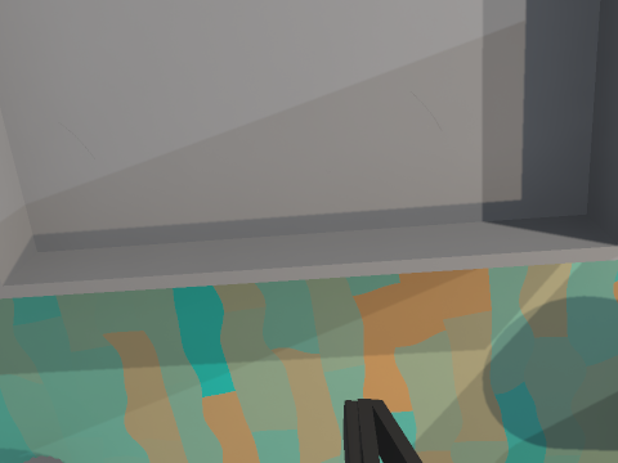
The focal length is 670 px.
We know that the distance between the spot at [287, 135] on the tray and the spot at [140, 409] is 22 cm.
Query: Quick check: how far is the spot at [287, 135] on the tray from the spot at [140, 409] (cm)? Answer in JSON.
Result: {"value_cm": 22}
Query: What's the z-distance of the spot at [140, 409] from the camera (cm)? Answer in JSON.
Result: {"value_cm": 46}
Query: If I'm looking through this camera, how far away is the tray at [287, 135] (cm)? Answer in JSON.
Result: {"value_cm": 38.1}
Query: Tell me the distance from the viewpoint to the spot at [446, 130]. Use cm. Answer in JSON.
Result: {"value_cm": 37.7}
